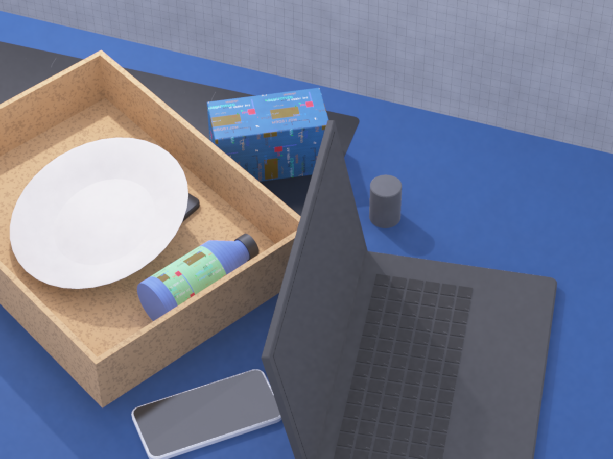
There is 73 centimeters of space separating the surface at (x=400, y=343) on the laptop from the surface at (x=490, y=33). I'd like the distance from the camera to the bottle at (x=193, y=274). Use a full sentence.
The range from the camera to the bottle at (x=193, y=274) is 206 centimeters.

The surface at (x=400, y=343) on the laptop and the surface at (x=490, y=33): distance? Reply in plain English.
Straight-line distance, the surface at (x=400, y=343) on the laptop to the surface at (x=490, y=33): 73 centimeters.

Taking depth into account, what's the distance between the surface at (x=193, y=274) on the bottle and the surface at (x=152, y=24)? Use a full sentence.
As the crow flies, the surface at (x=193, y=274) on the bottle to the surface at (x=152, y=24) is 89 centimeters.

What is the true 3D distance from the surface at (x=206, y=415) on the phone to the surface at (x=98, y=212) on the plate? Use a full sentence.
Going straight from the surface at (x=206, y=415) on the phone to the surface at (x=98, y=212) on the plate covers 34 centimeters.

